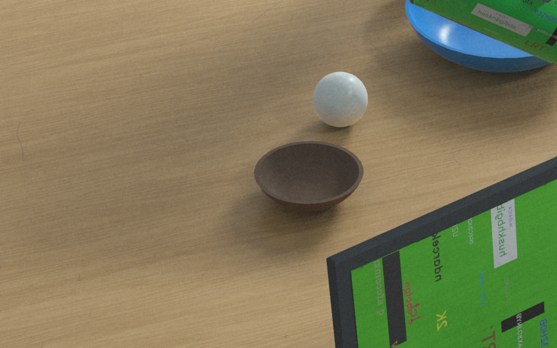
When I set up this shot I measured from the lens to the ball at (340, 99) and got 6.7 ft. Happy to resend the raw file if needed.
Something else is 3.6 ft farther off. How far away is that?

10.3 ft

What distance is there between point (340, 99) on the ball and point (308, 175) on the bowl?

0.3 ft

